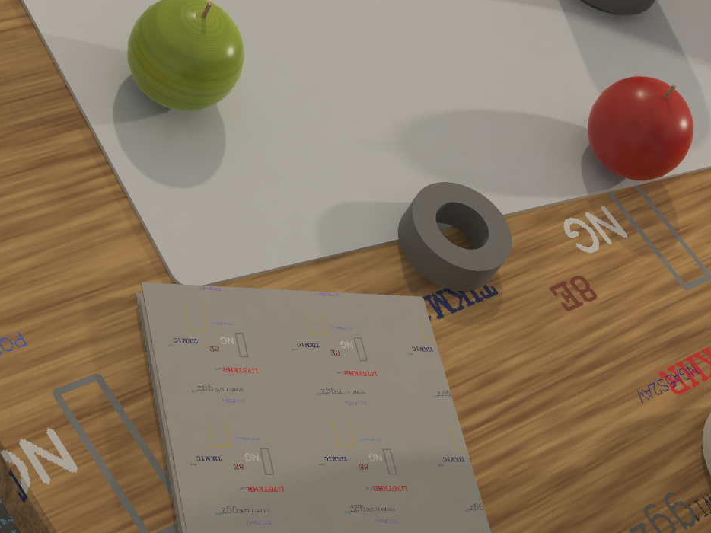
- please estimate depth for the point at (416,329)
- 89.3 centimetres
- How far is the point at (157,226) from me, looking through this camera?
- 87.4 centimetres
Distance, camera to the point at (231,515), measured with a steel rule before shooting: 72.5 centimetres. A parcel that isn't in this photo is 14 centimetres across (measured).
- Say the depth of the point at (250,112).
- 88.1 centimetres
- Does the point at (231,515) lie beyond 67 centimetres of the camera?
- Yep
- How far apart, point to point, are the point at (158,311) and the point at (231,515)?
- 10.4 centimetres
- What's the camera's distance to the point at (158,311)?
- 77.4 centimetres
